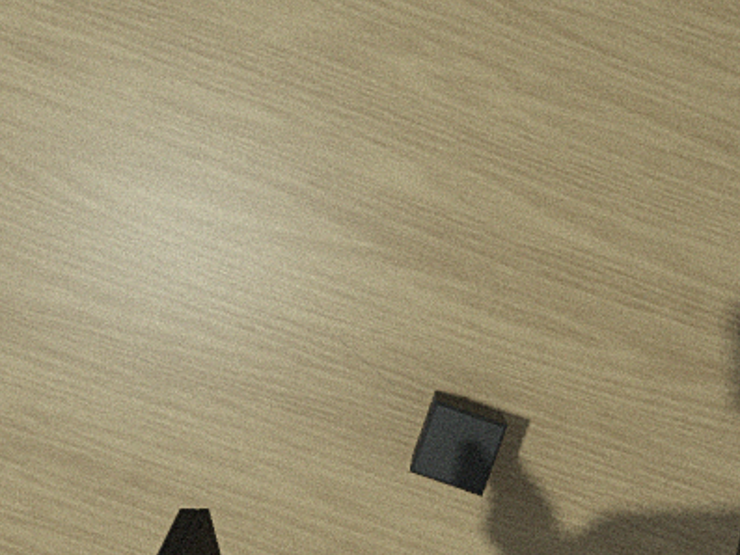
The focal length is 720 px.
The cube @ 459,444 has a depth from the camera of 25.9 centimeters.
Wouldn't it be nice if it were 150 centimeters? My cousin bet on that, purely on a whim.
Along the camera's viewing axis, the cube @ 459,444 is 25.9 centimeters out.
